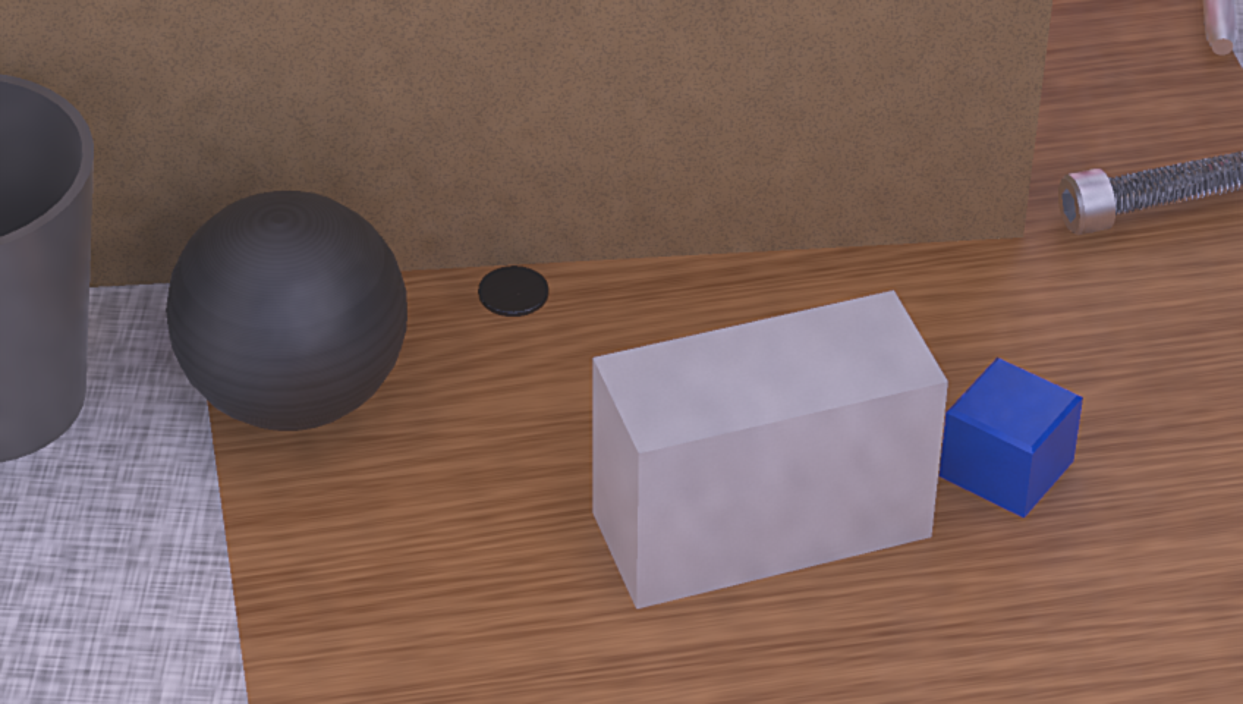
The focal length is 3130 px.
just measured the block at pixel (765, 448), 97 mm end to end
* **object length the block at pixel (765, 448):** 97 mm
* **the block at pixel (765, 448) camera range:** 809 mm
